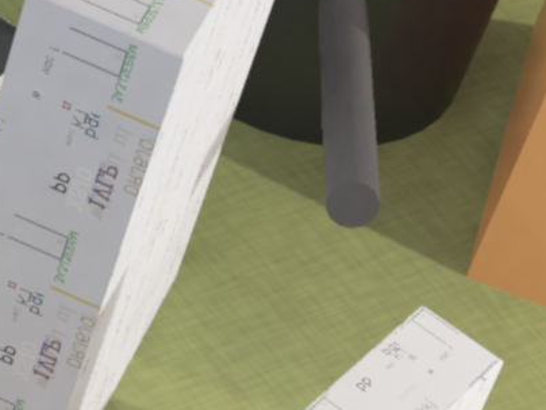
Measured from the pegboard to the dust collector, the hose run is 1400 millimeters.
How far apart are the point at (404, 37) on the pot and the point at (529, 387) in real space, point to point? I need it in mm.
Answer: 170 millimeters.
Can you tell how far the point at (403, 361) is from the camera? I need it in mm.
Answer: 1089 millimeters.
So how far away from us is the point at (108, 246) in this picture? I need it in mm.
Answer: 1071 millimeters.
